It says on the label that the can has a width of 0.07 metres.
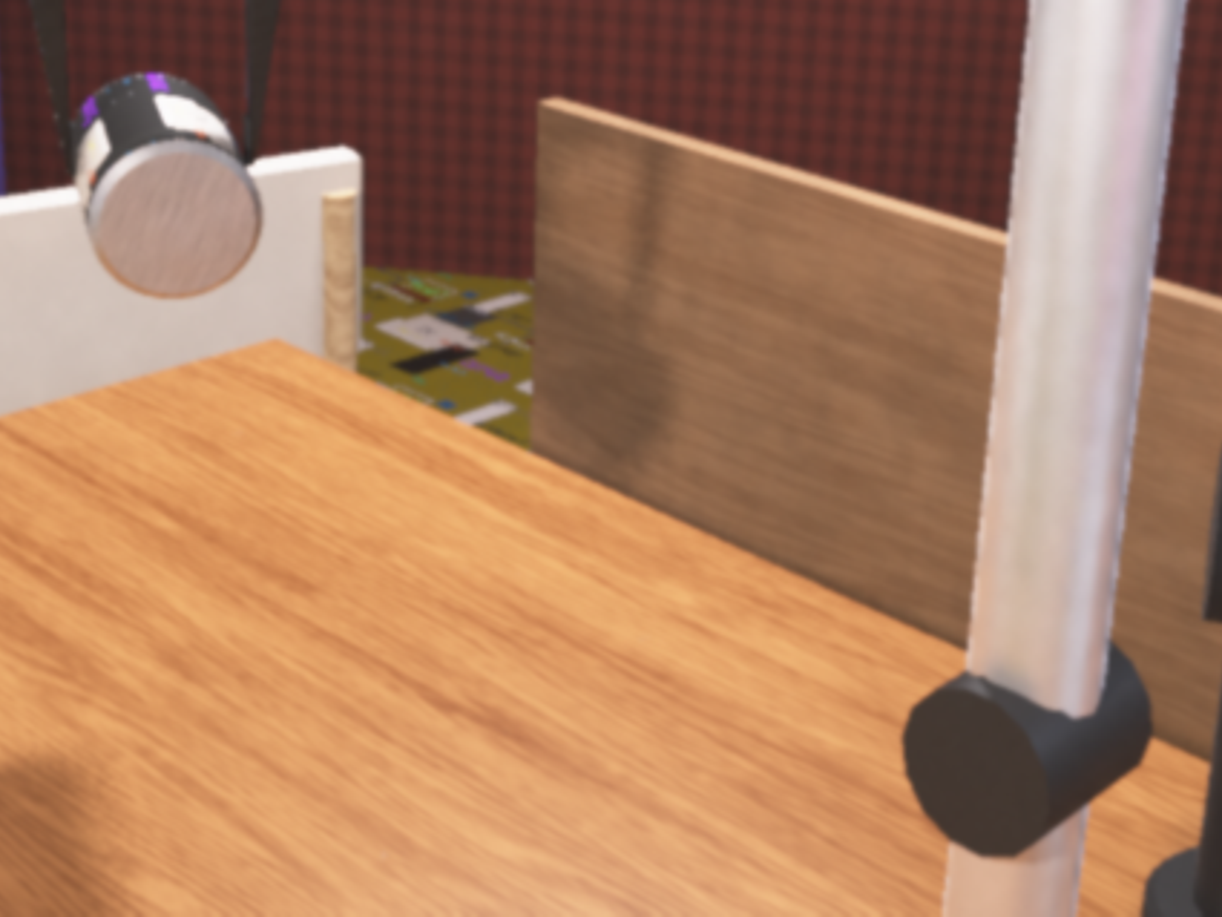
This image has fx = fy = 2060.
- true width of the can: 0.07 metres.
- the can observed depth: 0.894 metres.
